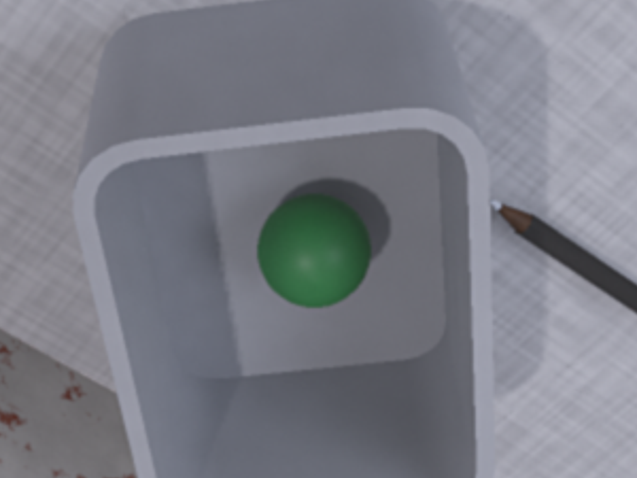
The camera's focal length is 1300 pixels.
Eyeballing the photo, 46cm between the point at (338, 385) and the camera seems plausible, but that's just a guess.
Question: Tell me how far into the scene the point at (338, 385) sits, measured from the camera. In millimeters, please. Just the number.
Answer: 497

